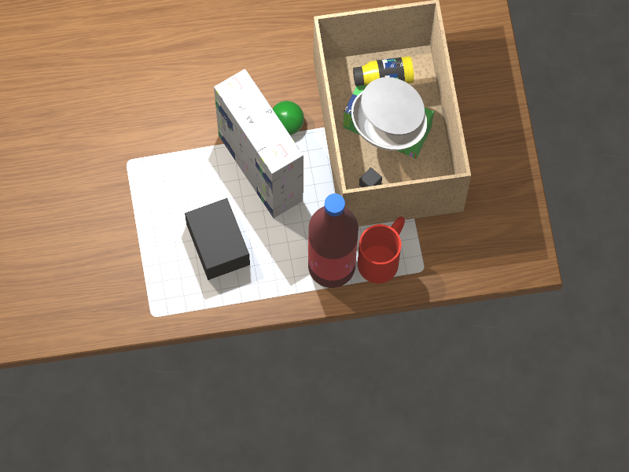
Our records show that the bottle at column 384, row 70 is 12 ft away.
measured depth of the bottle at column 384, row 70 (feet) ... 12
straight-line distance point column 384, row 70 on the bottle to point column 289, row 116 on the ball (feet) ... 0.6
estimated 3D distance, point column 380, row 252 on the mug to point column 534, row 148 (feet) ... 1.1
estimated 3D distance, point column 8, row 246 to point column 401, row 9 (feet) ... 2.5
